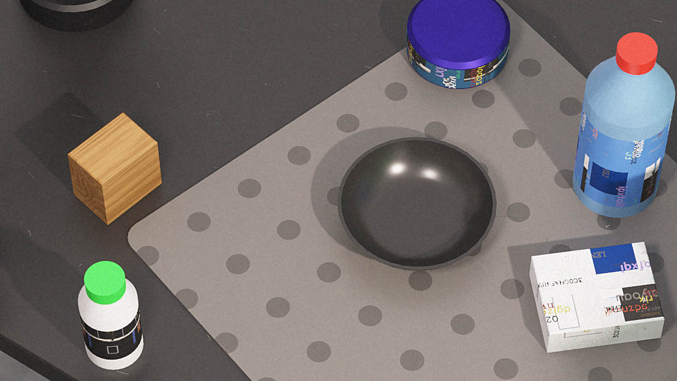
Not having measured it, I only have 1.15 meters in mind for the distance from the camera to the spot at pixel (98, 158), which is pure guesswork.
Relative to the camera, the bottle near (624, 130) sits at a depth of 1.87 meters.
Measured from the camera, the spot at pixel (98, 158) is 1.93 meters away.
